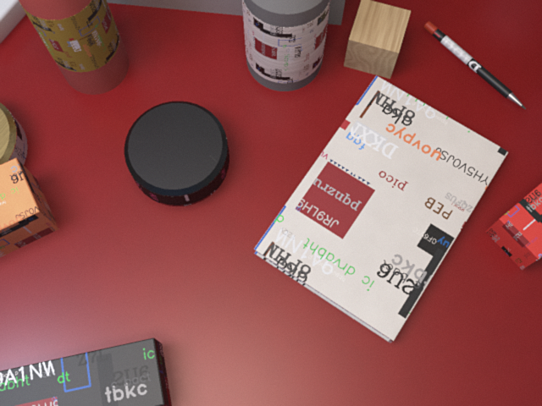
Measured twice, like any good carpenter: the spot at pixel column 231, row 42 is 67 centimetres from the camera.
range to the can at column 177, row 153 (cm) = 58.9
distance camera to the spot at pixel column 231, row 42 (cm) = 67
